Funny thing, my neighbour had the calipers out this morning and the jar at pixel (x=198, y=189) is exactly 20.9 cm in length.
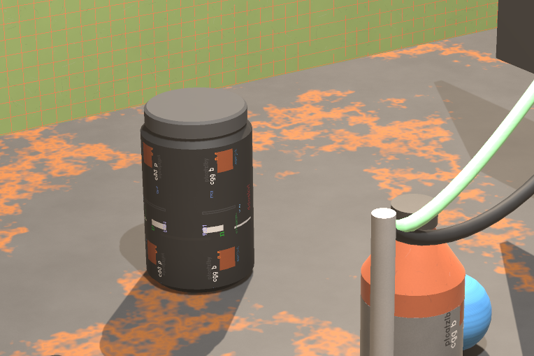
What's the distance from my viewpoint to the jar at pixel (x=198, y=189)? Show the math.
Physical size = 20.9 cm (given)
Endpoints: (195, 87), (200, 291)
Size in pixels = sqrt((200 - 195)^2 + (291 - 87)^2) = 204 px
Focal length ≈ 1470 px
Depth = focal length * physical size / size in pixels = 1470 * 20.9 / 204 = 150.6 cm
